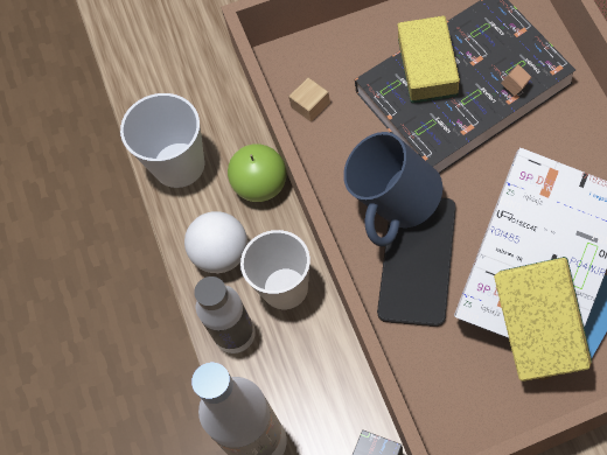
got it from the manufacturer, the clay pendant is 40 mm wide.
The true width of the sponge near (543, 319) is 74 mm.
